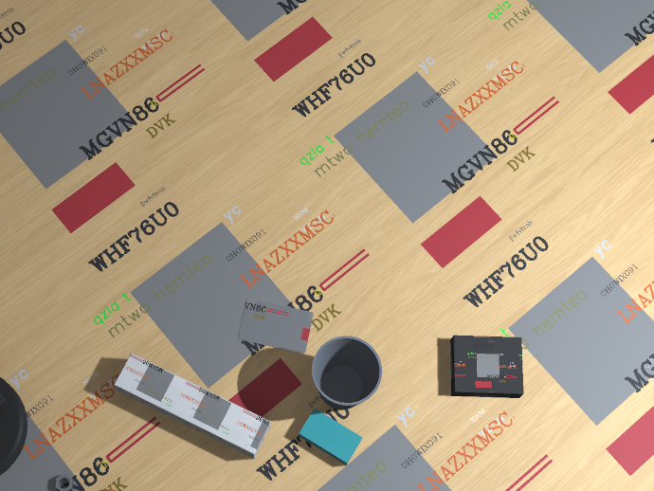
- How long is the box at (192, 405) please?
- About 0.2 metres.
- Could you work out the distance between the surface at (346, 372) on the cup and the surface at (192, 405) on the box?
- About 0.2 metres.
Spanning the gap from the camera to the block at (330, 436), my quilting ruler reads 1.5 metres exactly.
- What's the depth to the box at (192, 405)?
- About 1.5 metres.
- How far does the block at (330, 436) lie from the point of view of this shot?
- 1.5 metres.
